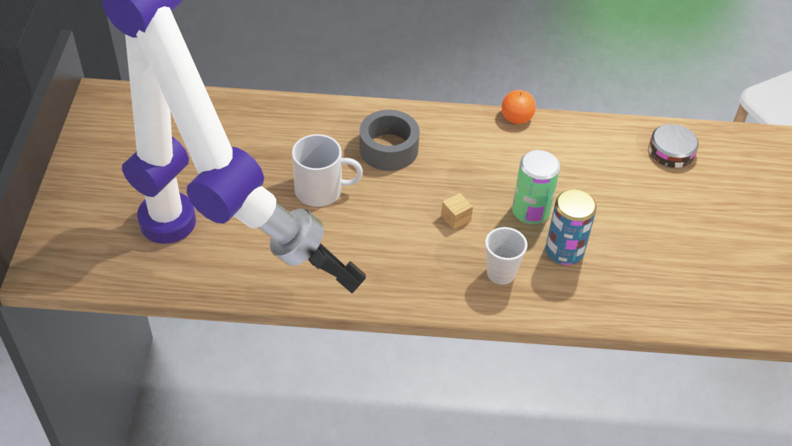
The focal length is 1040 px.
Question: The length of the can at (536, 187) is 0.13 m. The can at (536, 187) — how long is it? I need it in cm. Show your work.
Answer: Actual size = 13.0 cm (as stated)
No estimate is needed, so the answer is 13.0 cm.
